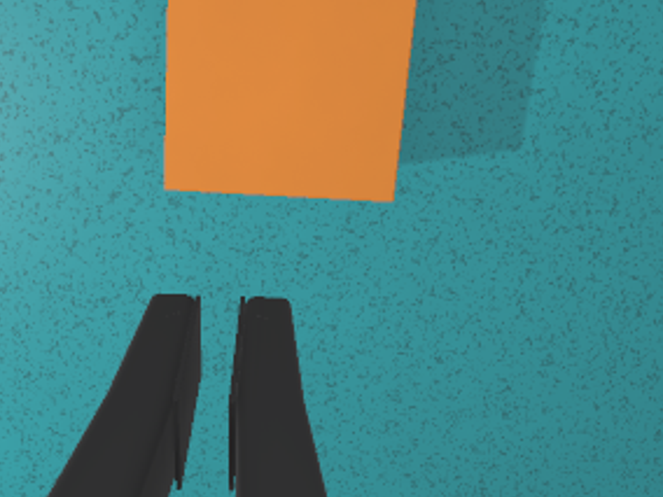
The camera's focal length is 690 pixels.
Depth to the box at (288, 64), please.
324 millimeters
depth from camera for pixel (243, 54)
320 millimeters
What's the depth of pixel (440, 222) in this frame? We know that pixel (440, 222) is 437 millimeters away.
437 millimeters
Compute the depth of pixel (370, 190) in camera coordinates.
351 millimeters
